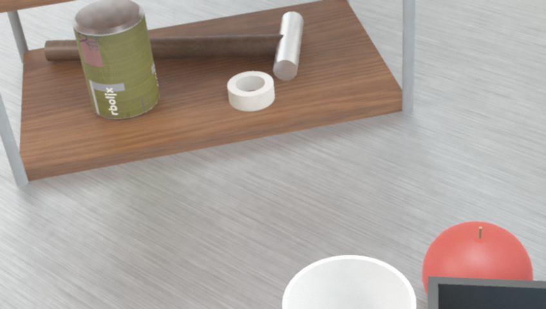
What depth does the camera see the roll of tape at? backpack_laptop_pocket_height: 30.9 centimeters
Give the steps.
Real size ≈ 4.8 cm
Edges: (228, 93), (273, 89)
Size in pixels = √((273 − 228)² + (93 − 89)²) = 45 px
Focal length ≈ 880 px
Depth = focal length × real size / size in pixels = 880 × 4.8 / 45 = 93.9 cm
